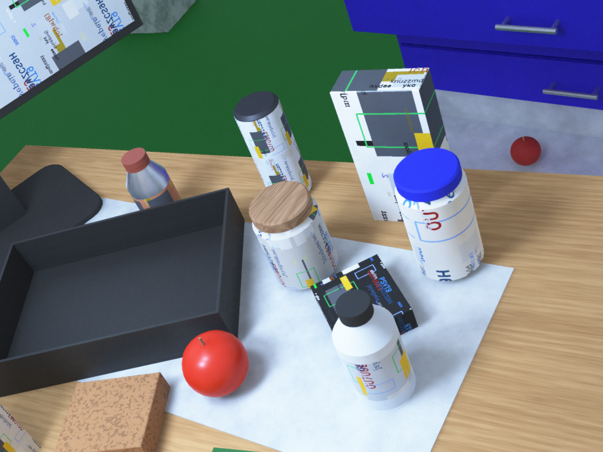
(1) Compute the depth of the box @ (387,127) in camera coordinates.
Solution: The camera is 82 cm from the box @ (387,127).
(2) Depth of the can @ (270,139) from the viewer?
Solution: About 92.6 cm from the camera.
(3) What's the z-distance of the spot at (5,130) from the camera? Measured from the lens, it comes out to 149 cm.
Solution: Using the given value, 149 cm.
